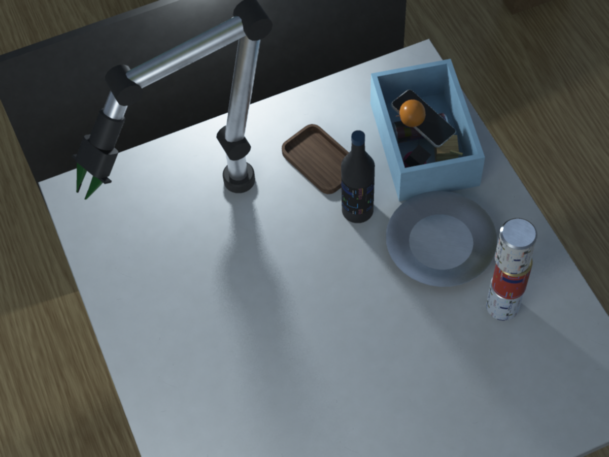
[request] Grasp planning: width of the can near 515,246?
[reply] ~7 cm
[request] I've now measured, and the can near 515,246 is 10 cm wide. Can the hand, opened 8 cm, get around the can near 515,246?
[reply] no
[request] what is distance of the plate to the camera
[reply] ~369 cm
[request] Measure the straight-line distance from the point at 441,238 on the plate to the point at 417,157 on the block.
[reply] ~28 cm
